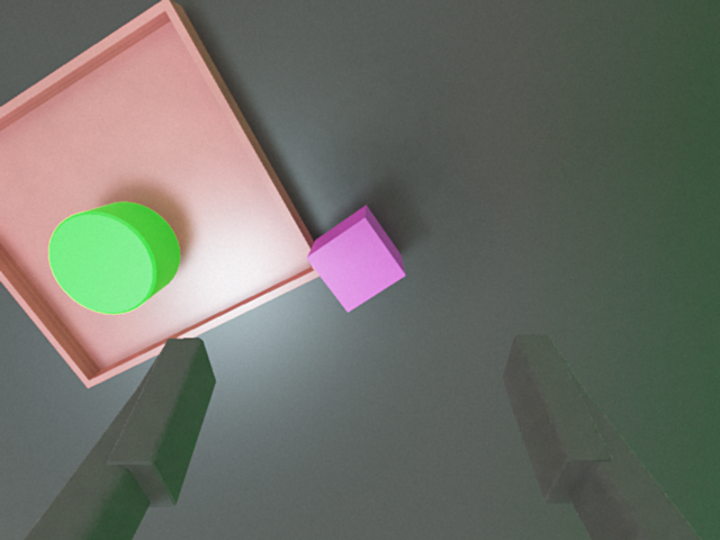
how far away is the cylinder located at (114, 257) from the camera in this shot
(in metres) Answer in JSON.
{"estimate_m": 0.196}
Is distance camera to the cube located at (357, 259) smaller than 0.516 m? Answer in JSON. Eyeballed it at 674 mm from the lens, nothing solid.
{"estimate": true}
